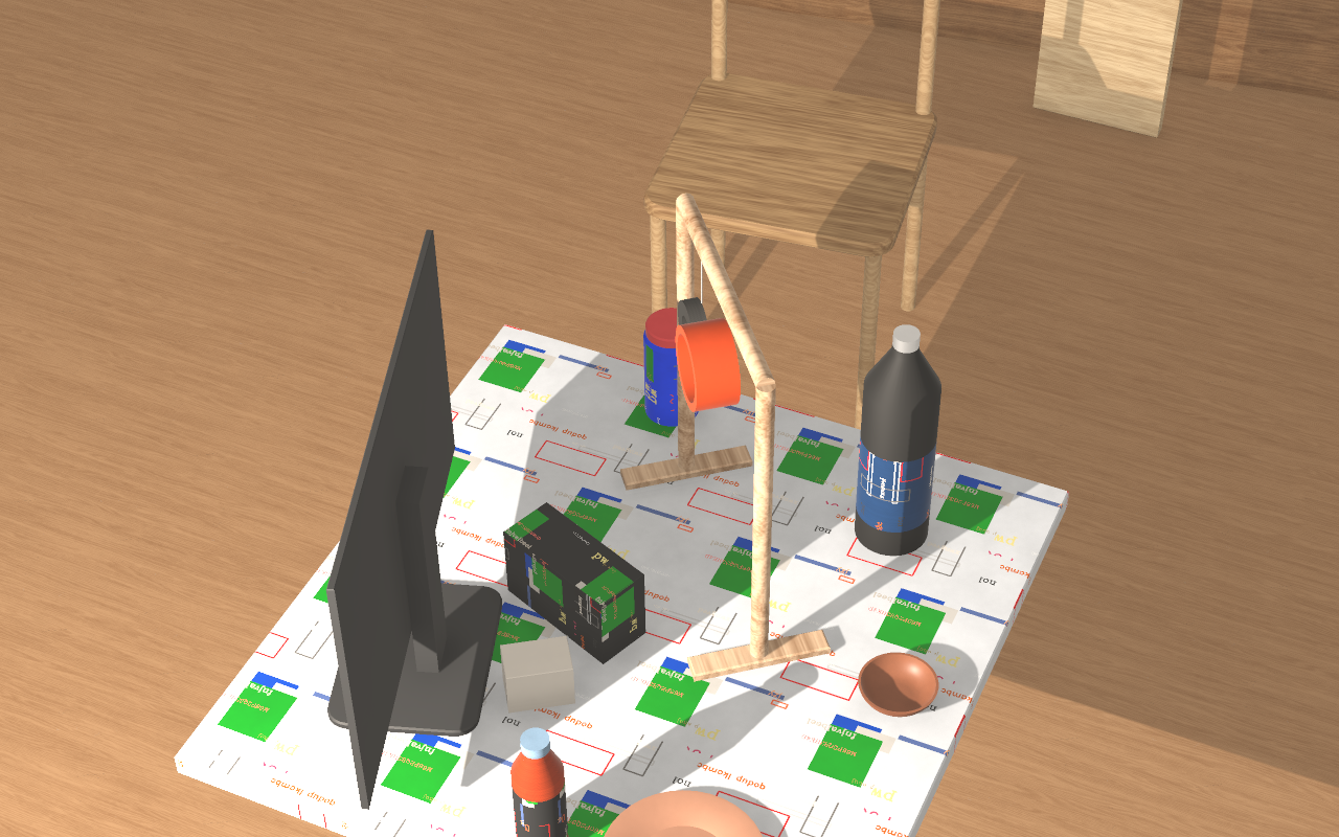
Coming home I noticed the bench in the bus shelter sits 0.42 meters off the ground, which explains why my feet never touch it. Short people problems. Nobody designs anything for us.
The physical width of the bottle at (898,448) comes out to 0.09 meters.
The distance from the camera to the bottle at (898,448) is 2.65 meters.
